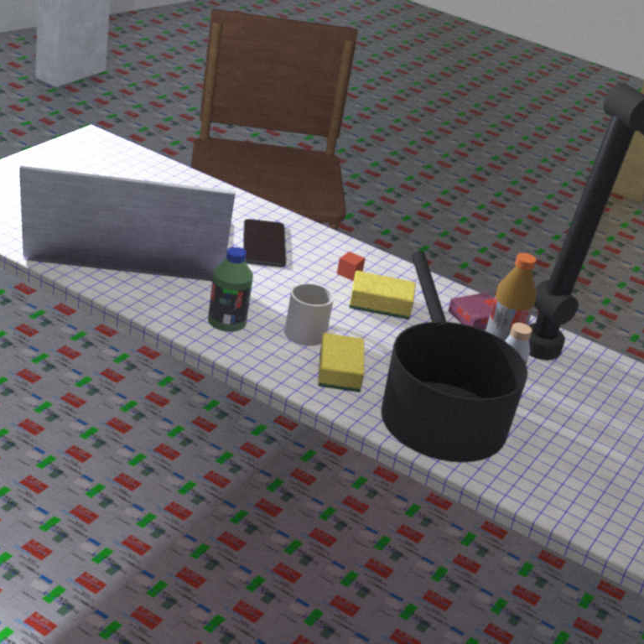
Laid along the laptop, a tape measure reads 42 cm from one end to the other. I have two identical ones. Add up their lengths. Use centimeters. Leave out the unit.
84
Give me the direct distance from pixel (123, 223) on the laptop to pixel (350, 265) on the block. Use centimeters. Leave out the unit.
52
